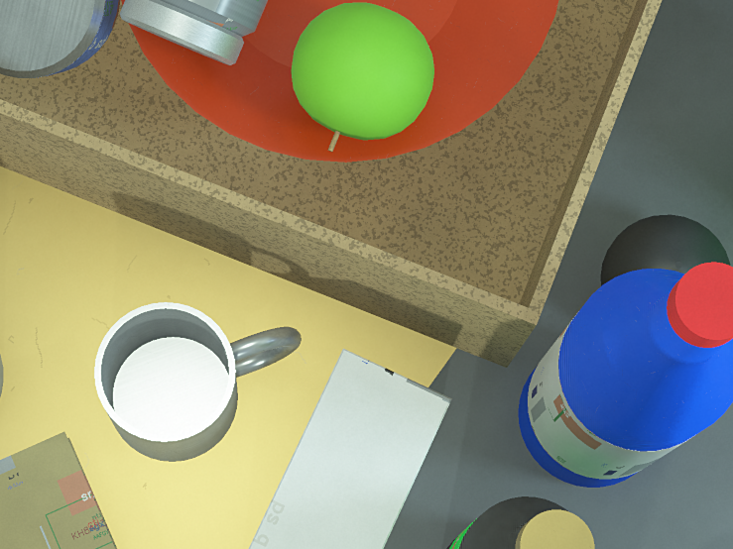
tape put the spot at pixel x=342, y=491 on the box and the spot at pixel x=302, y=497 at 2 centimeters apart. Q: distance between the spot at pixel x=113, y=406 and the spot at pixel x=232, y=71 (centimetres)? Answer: 18.6 centimeters
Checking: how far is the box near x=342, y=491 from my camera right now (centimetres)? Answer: 97 centimeters
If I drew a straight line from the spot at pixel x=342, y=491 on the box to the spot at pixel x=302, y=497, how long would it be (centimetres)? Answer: 2 centimeters
